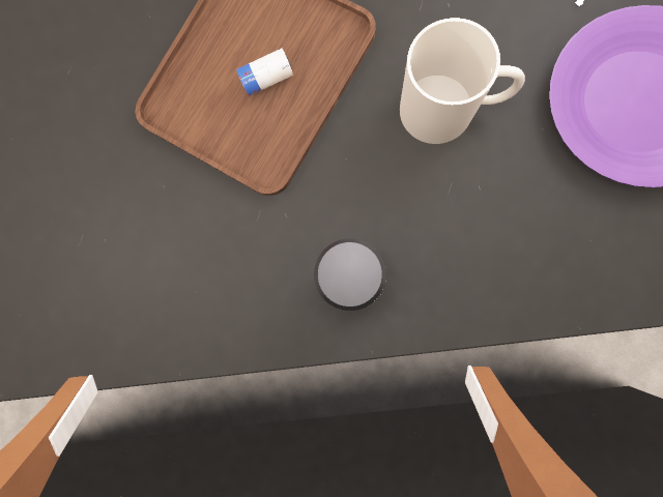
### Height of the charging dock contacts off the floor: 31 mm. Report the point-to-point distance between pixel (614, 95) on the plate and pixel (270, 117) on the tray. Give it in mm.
roughly 407 mm

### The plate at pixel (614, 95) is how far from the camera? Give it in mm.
Looks like 490 mm.

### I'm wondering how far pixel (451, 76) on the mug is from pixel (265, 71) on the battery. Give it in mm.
Around 222 mm, point to point.

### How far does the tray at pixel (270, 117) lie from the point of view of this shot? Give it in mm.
About 527 mm.

